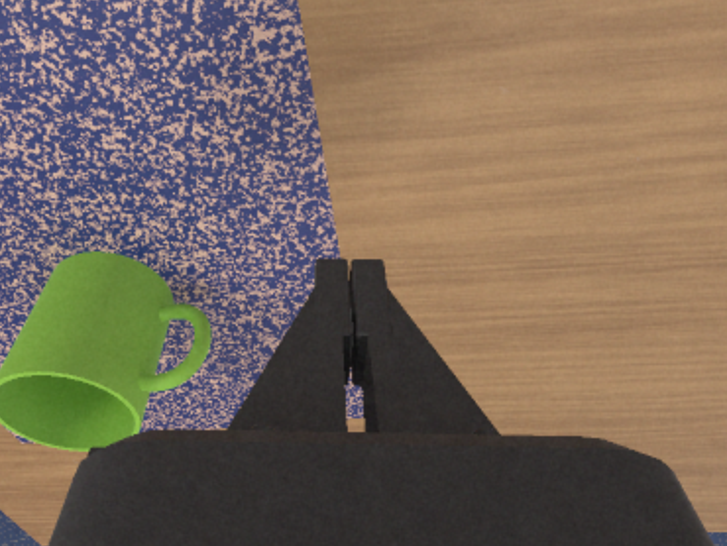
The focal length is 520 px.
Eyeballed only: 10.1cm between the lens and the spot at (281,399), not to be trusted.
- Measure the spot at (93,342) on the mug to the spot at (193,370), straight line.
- 5.6cm
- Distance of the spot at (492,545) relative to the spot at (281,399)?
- 4.7cm
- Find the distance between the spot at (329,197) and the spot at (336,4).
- 10.5cm
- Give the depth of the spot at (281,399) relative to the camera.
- 9.9cm
